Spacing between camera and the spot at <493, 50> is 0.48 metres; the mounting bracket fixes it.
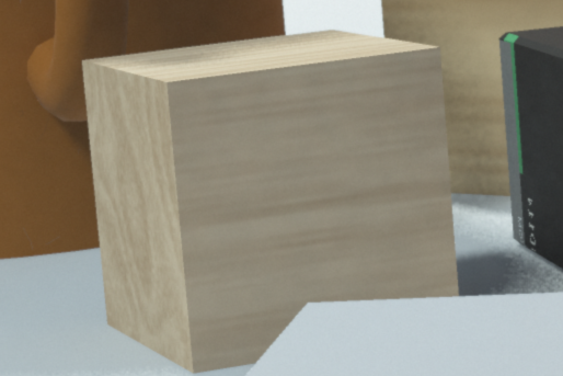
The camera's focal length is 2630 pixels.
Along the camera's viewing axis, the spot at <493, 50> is 0.48 metres out.
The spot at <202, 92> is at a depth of 0.357 metres.
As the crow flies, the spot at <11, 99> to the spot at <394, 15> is 0.079 metres.
